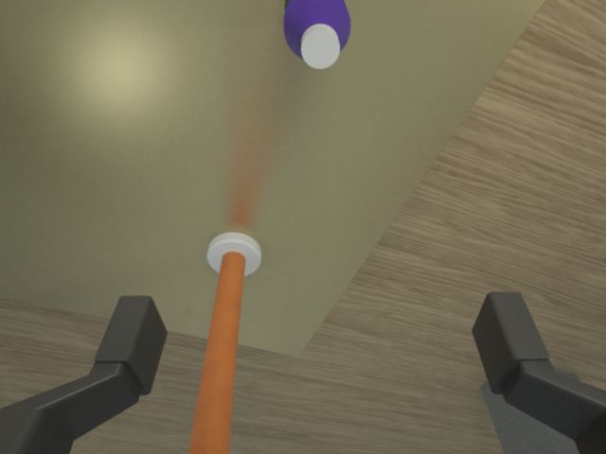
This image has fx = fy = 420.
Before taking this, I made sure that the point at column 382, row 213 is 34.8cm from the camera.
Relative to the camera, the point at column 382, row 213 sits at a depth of 34.8cm.
